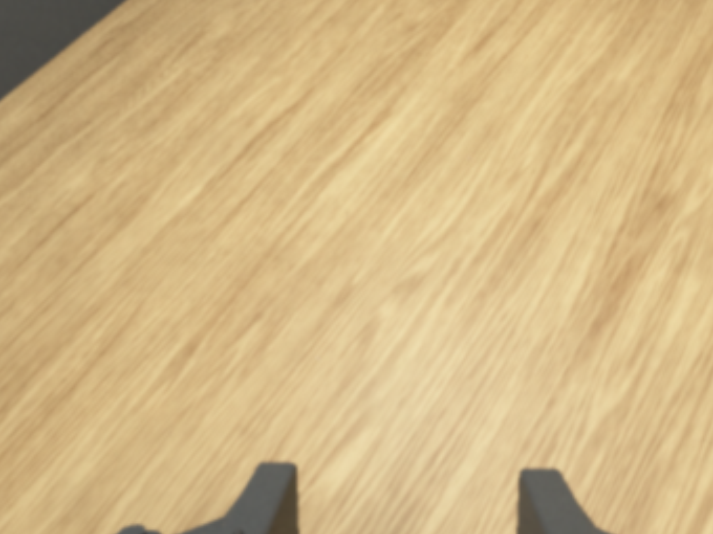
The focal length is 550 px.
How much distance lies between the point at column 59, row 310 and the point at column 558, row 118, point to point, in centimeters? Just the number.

33.5

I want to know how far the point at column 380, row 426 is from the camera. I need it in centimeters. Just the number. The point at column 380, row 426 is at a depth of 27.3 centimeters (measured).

27.3

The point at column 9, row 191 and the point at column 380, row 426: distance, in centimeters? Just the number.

36.2

